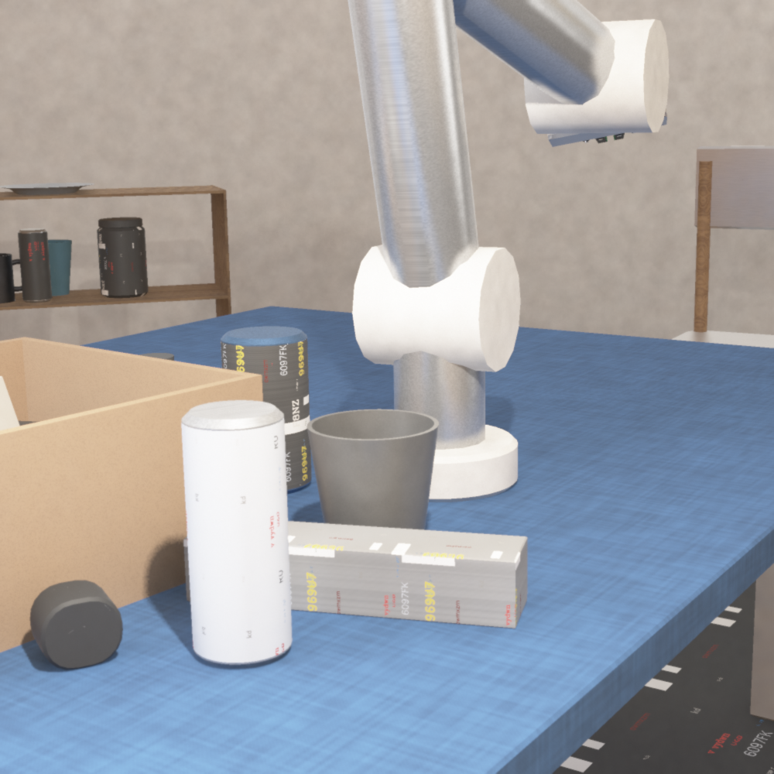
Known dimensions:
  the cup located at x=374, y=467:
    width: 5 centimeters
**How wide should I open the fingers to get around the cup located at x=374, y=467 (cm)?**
5

